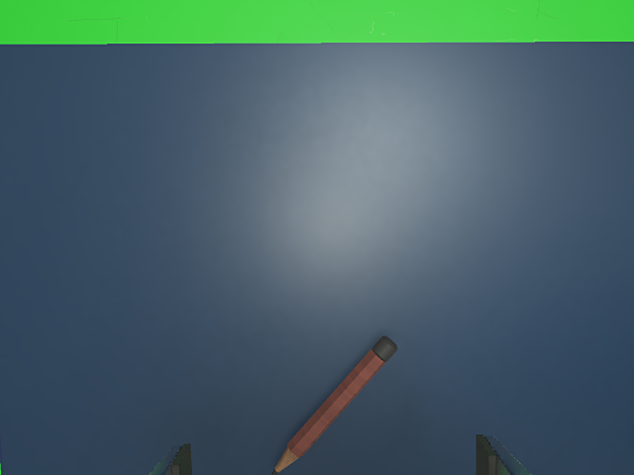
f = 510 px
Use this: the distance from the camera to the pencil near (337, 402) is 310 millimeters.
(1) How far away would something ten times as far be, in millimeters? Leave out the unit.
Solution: 3100
